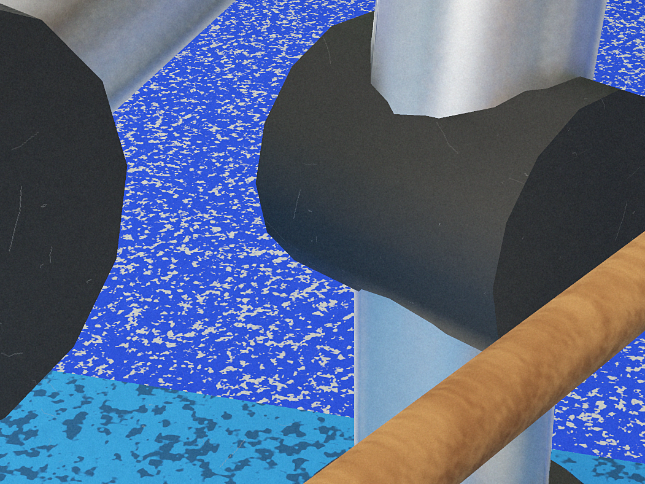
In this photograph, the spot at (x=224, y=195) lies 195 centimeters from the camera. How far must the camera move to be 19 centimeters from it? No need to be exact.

176 centimeters.

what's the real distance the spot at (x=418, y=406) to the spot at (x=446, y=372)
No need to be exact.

Approximately 25 centimeters.

